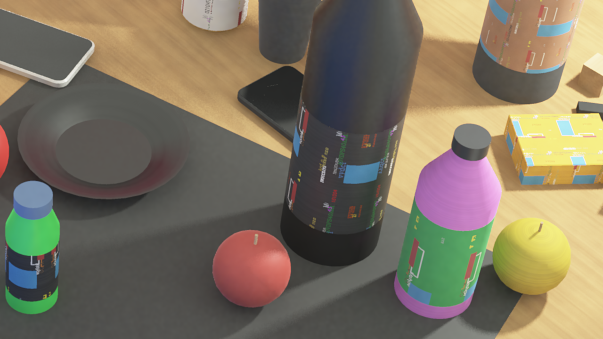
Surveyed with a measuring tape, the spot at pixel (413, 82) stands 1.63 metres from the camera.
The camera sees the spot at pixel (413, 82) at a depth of 1.63 metres.
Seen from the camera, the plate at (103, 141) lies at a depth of 1.51 metres.
